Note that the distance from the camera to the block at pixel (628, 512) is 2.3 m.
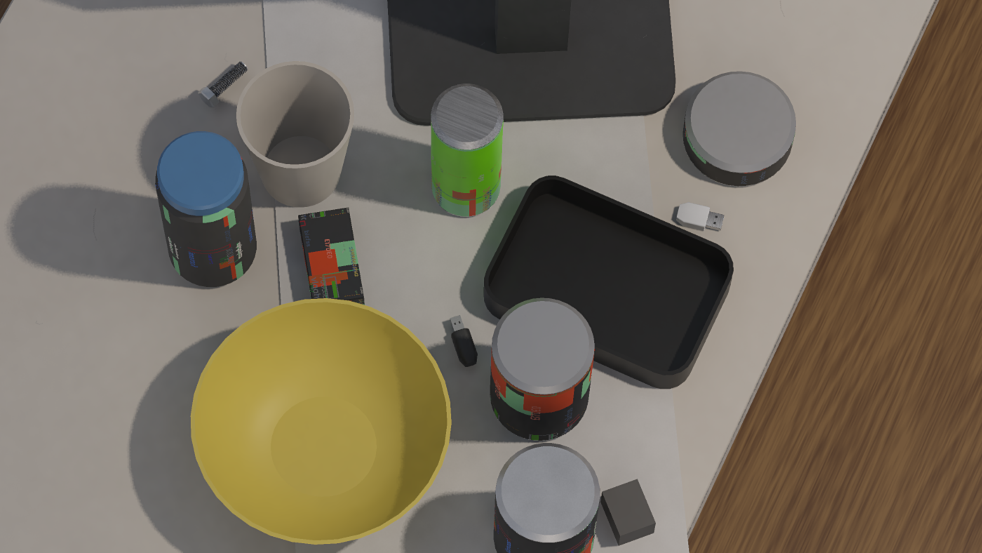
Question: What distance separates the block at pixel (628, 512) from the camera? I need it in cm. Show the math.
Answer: Distance from the camera = 230.0 cm (as stated)
No estimate is needed, so the answer is 230.0 cm.
